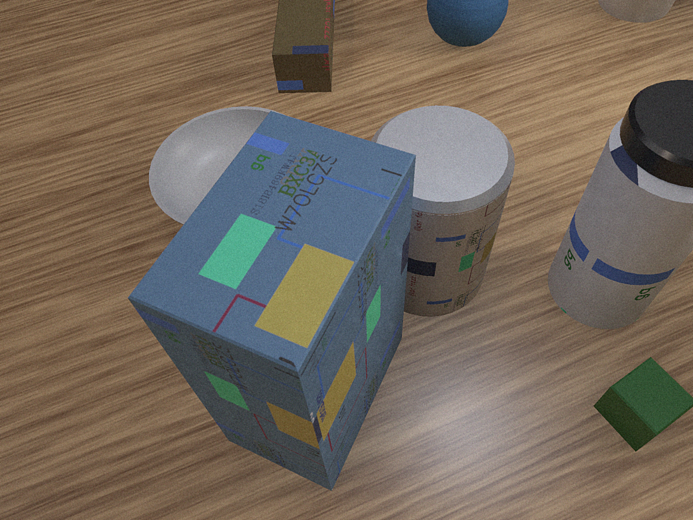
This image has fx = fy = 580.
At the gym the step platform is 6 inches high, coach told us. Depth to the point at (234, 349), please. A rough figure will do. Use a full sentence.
Along the camera's viewing axis, the point at (234, 349) is 7 inches out.
